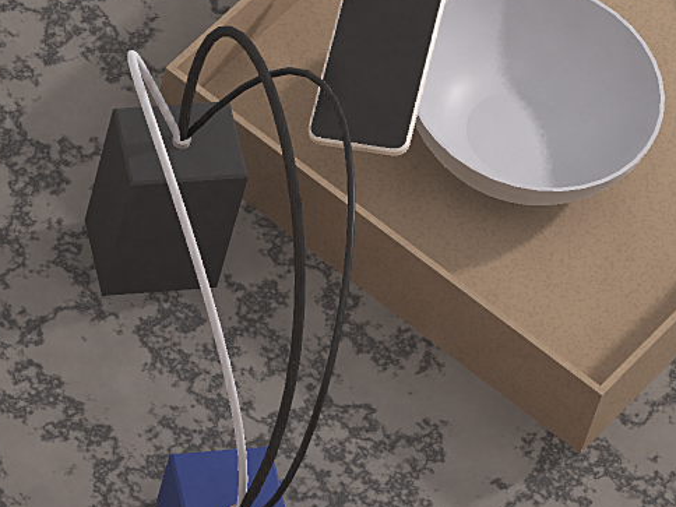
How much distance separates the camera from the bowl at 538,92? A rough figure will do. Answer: 16 feet.
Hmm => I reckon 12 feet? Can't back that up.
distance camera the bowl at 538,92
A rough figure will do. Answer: 16 feet.
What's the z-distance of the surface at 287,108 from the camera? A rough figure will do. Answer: 16 feet.
